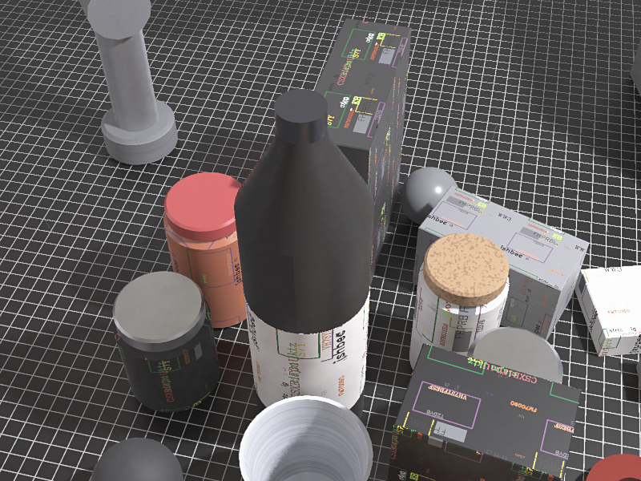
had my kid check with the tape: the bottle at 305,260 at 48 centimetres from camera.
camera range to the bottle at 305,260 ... 48 centimetres
